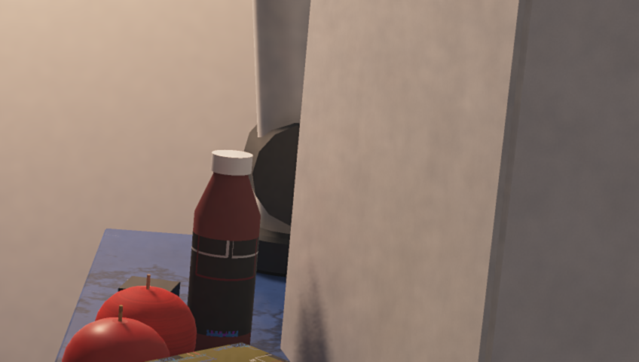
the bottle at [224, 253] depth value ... 110.5 cm
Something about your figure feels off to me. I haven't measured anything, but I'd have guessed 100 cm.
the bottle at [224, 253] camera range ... 110.5 cm
